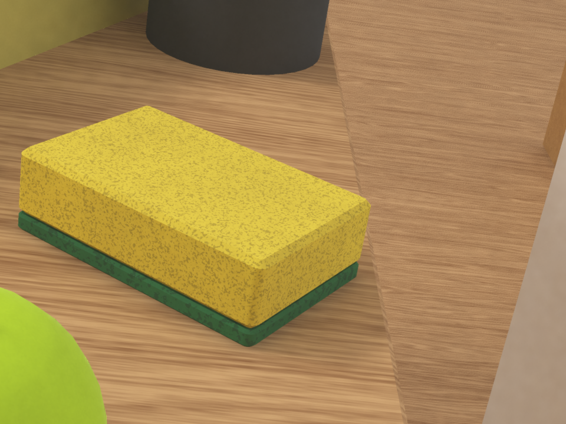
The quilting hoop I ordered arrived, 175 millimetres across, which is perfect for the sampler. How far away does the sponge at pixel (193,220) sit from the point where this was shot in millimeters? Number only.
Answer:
337
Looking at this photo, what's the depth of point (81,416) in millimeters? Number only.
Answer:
220
